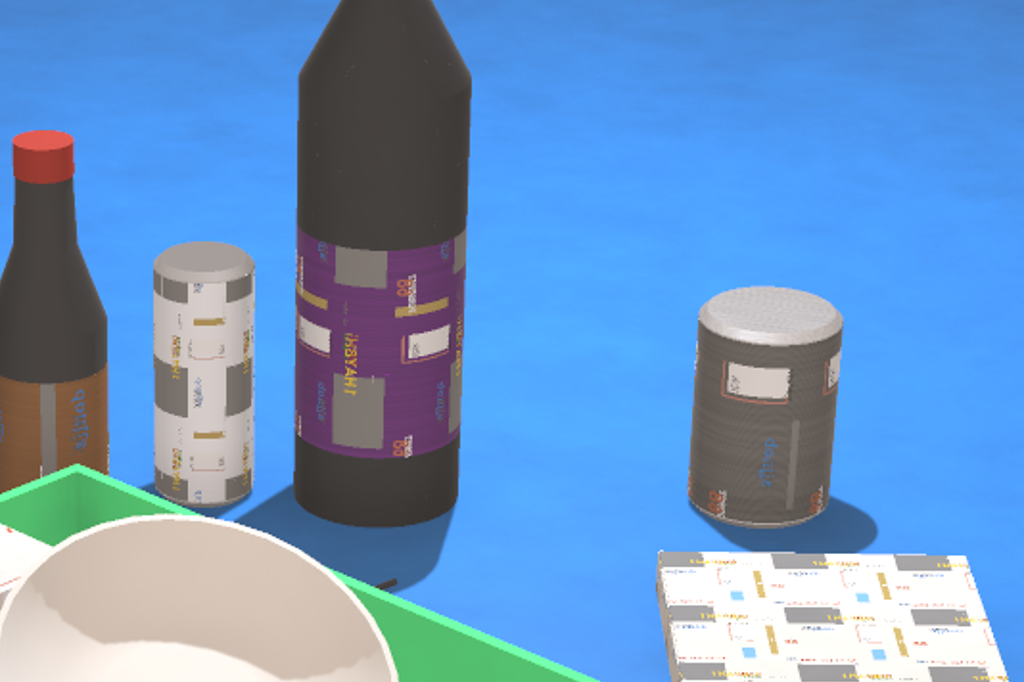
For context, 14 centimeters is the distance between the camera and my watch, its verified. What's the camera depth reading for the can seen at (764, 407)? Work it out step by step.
Actual size ~ 7.2 cm
Opposite edges: (694, 402), (835, 413)
Apparent size = sqrt((835 - 694)**2 + (413 - 402)**2) = 141 px
Focal length ~ 3650 px
Distance = focal length * actual size / apparent size = 3650 * 7.2 / 141 = 186.4 cm
